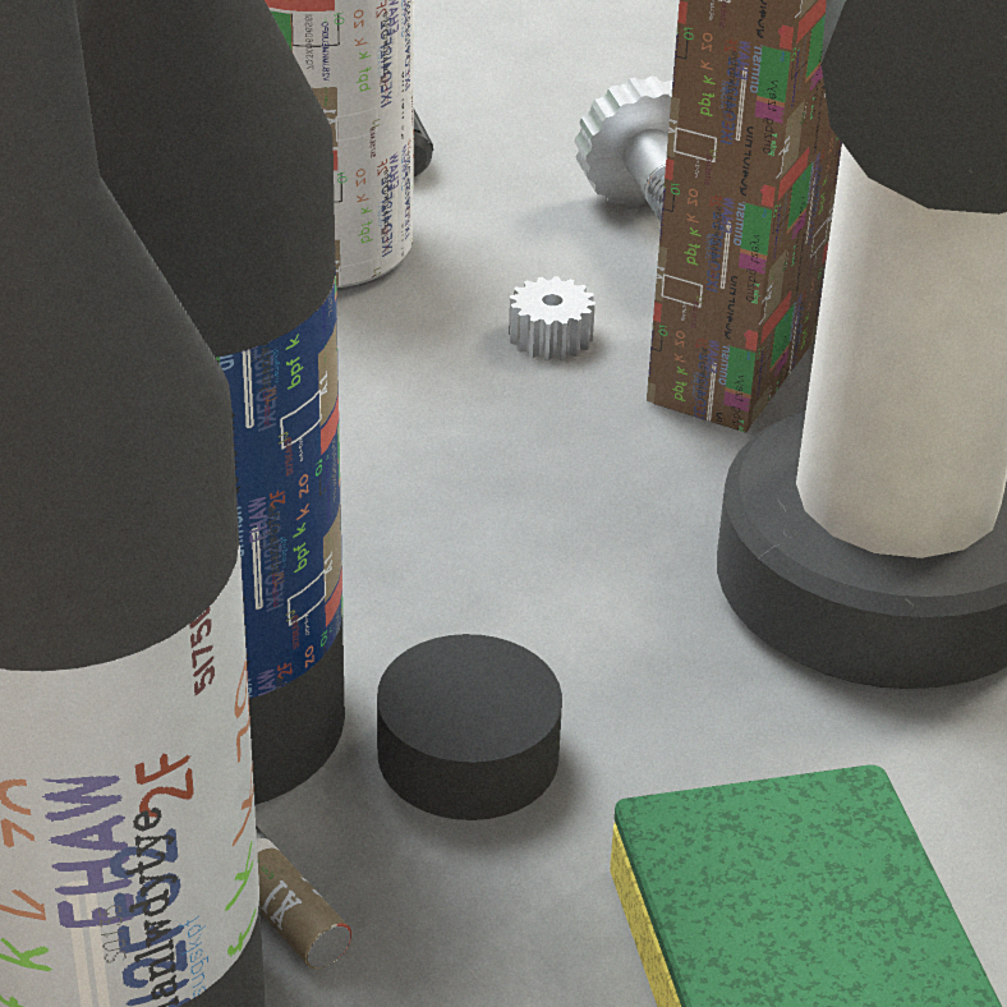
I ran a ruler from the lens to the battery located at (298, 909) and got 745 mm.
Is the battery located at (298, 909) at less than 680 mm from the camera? no
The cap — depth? The cap sits 793 mm from the camera.
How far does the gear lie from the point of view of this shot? The range from the camera to the gear is 1000 mm.
